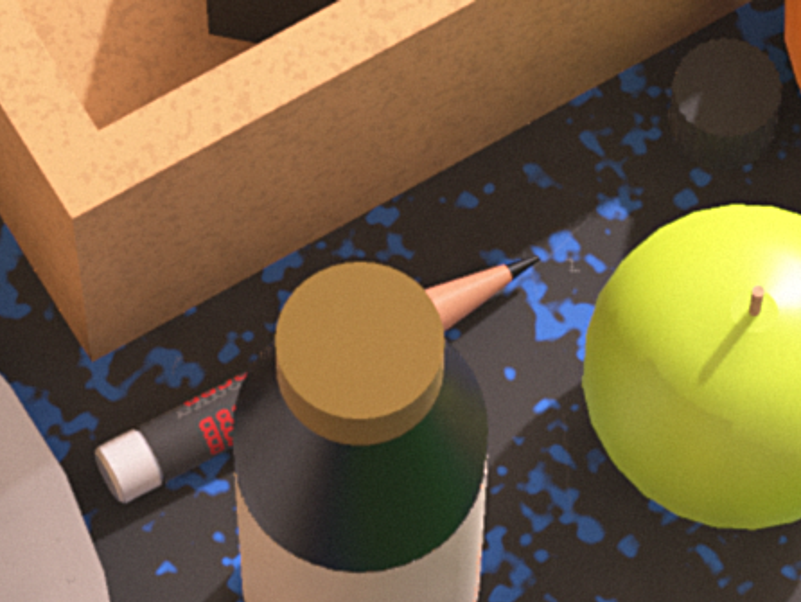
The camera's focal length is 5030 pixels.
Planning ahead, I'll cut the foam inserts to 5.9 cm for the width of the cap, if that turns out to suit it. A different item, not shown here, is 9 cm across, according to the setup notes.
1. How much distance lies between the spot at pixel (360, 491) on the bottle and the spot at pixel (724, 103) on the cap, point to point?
I'd say 17.2 cm.
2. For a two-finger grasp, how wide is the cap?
Probably around 2.2 cm.
